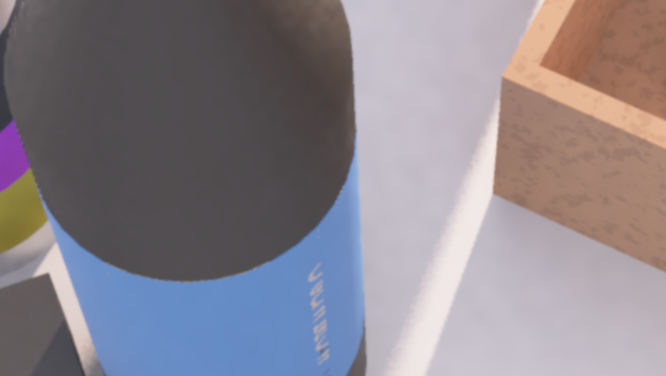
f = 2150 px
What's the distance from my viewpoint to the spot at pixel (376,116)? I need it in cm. Roughly 67.1 centimeters
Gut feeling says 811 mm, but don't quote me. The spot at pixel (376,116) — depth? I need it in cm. Roughly 67.1 centimeters
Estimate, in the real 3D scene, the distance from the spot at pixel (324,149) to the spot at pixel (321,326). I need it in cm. Roughly 9 centimeters
